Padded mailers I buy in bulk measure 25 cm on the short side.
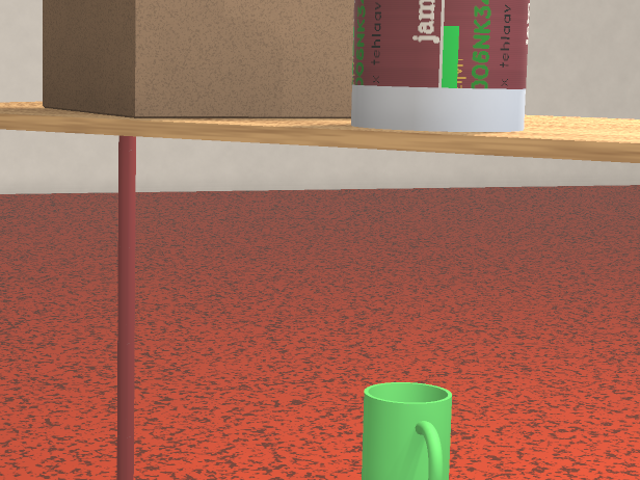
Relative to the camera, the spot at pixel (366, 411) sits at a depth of 98 cm.
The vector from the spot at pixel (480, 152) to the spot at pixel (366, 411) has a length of 57 cm.
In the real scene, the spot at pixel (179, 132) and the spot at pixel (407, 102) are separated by 9 cm, point to point.
